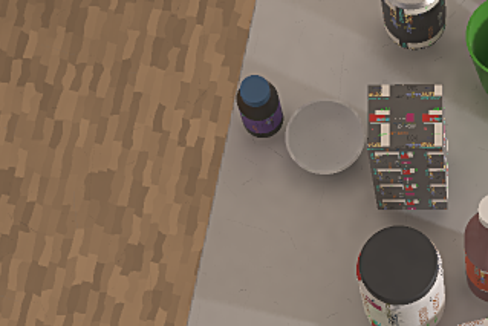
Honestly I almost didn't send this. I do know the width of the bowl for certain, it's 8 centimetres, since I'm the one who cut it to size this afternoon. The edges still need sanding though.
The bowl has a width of 8 centimetres.
